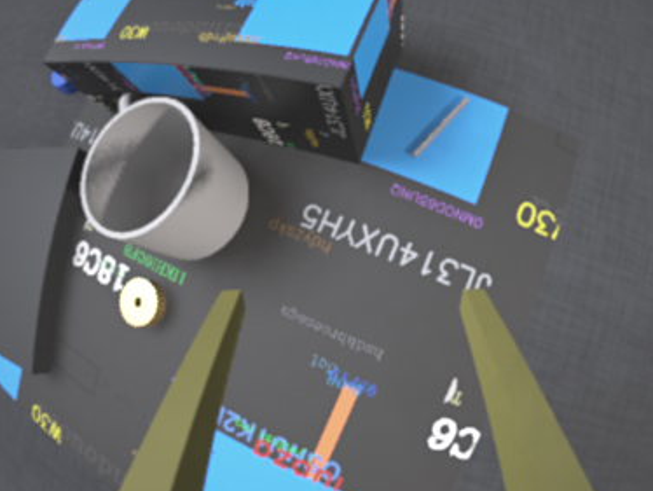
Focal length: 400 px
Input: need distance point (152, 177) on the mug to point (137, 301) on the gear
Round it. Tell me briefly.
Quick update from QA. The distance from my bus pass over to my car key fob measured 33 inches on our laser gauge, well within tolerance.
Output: Straight line: 4 inches.
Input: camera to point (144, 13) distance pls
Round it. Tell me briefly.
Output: Somewhere near 8 inches.
